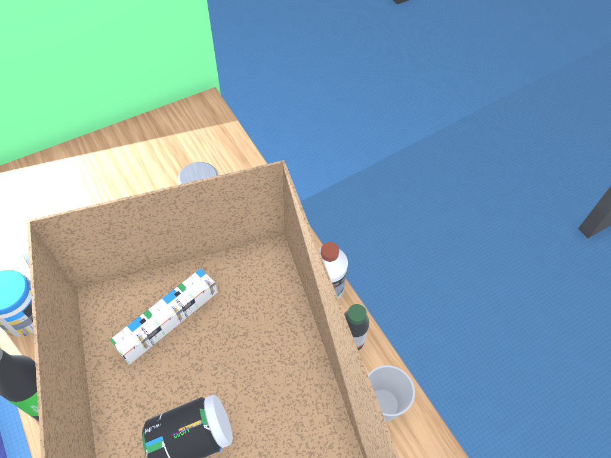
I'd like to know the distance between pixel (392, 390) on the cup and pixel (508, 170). 144.6cm
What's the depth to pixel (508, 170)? 212.9cm
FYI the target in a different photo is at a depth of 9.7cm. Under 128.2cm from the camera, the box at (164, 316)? yes
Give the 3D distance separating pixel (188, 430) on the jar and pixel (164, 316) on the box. 21.7cm
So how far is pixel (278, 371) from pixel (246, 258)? 22.7cm
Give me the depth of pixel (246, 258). 106cm
